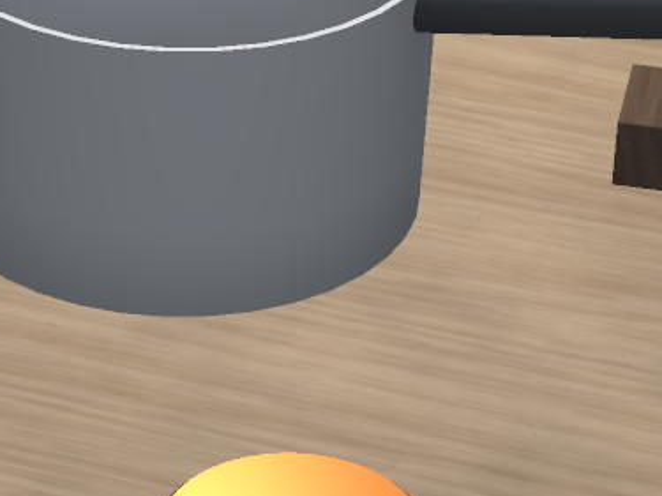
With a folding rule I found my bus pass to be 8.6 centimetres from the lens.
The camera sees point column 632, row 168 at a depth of 131.2 centimetres.
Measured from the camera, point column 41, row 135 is 119.4 centimetres away.
